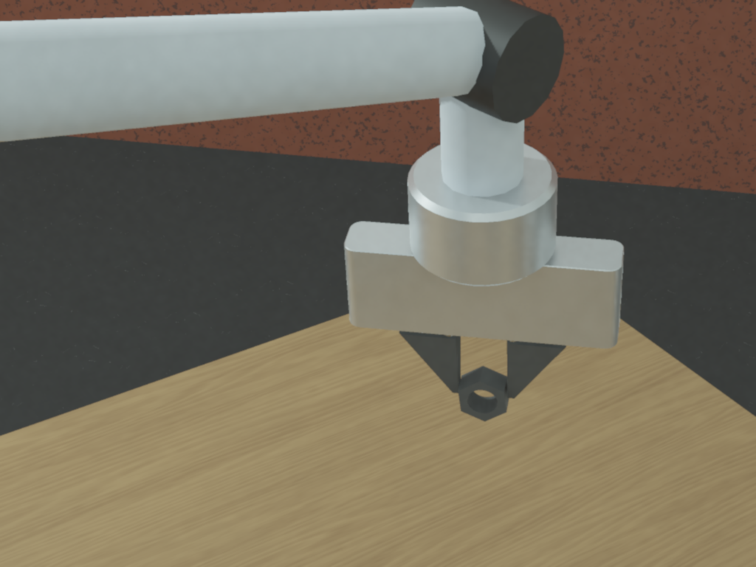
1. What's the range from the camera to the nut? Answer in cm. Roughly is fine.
The camera is 89 centimeters from the nut.
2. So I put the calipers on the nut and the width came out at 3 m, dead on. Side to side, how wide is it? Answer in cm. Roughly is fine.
About 3 centimeters, going by the photo. Is 3 m a typo?
